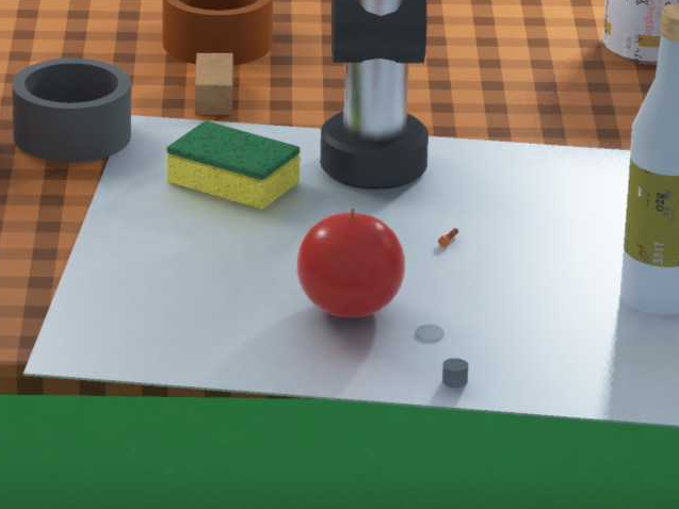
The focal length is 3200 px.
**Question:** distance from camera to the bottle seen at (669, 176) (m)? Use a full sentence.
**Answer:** The range from the camera to the bottle seen at (669, 176) is 2.3 metres.

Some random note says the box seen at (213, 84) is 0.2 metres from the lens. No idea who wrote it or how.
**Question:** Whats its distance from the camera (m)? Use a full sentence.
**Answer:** Seen from the camera, the box seen at (213, 84) lies at a depth of 2.6 metres.

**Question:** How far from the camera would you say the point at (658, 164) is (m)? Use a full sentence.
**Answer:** The point at (658, 164) sits 2.3 metres from the camera.

